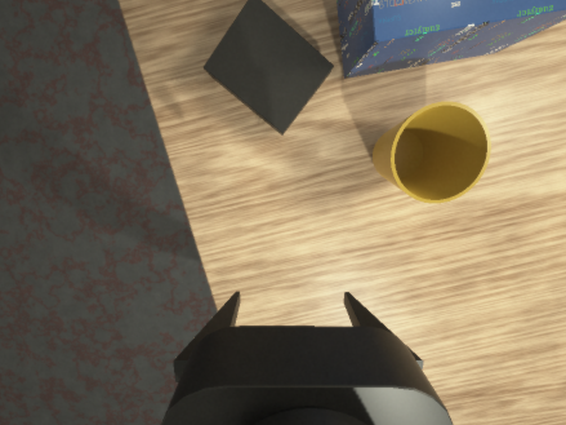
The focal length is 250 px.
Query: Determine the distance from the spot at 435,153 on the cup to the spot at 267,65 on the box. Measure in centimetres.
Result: 19.1
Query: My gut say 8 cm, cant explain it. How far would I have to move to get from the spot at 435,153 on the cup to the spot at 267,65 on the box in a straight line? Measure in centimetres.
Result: 19.1
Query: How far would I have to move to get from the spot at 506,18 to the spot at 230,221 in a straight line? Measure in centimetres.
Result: 29.2
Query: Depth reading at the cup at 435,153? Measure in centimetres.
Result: 26.2
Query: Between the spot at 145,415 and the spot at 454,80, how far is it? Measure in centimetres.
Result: 197.4
